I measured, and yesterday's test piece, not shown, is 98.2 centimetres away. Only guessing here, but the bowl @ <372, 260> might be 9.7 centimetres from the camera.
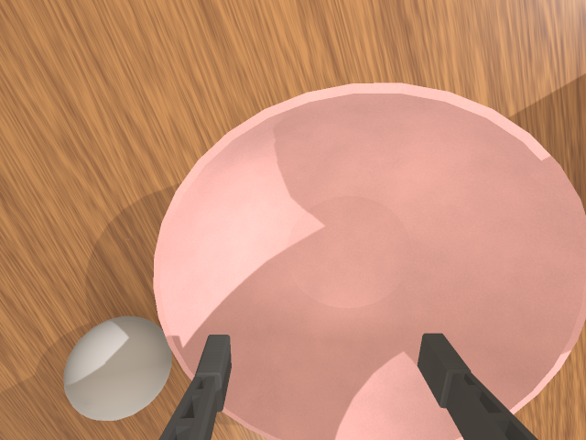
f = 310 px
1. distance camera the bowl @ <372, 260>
17.6 centimetres.
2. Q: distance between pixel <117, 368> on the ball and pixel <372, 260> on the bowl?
14.7 centimetres.
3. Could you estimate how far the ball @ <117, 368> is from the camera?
16.1 centimetres.
